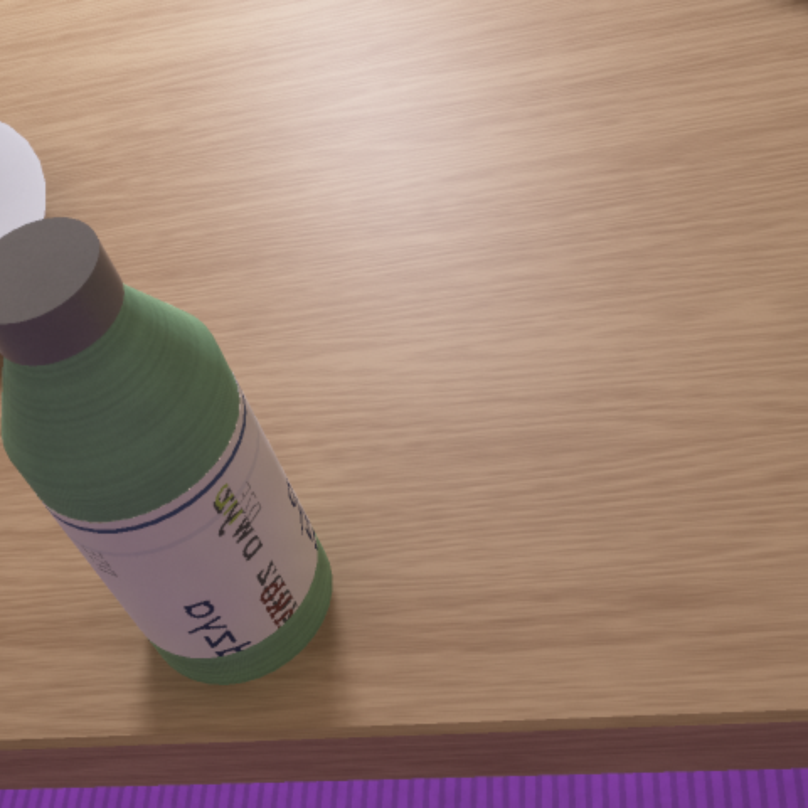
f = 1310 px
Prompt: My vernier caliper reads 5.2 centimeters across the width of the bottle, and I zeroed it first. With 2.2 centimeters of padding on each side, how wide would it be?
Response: 9.6 centimeters

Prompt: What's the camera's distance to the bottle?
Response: 28.1 centimeters

